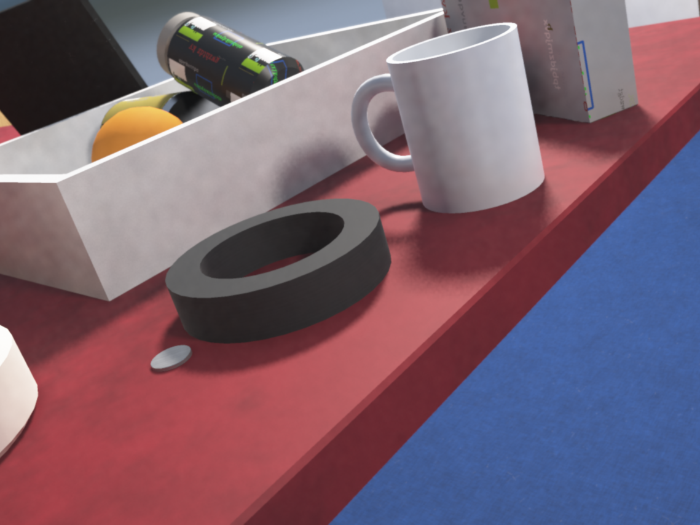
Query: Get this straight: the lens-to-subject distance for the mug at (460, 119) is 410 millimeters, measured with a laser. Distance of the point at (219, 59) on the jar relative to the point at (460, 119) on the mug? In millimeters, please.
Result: around 274 millimeters
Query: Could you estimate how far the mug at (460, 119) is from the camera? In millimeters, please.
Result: 410 millimeters
